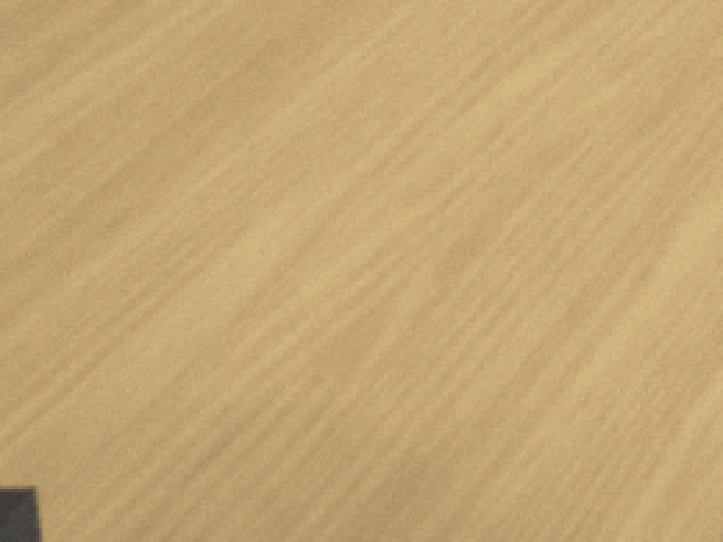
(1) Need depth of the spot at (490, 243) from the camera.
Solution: 25.1 cm
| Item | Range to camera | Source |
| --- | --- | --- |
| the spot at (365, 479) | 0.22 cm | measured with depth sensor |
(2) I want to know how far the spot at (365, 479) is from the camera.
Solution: It looks closer to 22.6 cm, so I'd double-check that 0.22 cm.
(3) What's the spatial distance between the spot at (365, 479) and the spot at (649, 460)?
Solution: 9.5 cm
